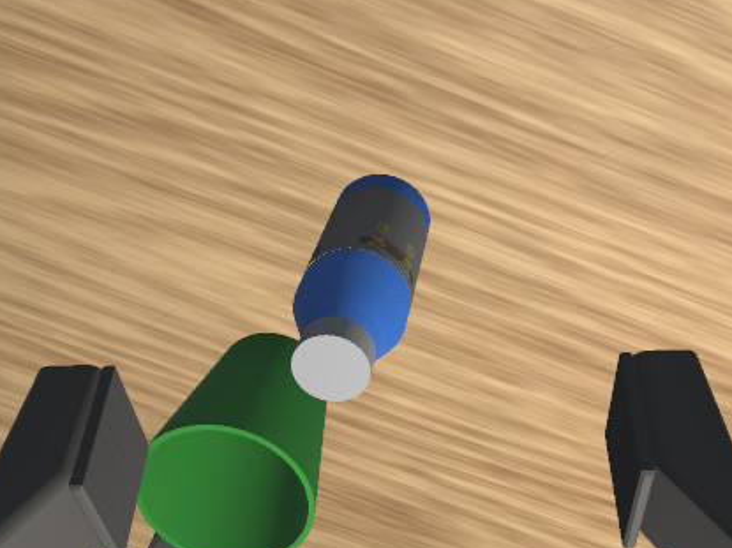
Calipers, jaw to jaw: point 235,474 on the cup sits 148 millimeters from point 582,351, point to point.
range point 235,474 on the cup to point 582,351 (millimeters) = 148
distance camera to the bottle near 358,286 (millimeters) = 289
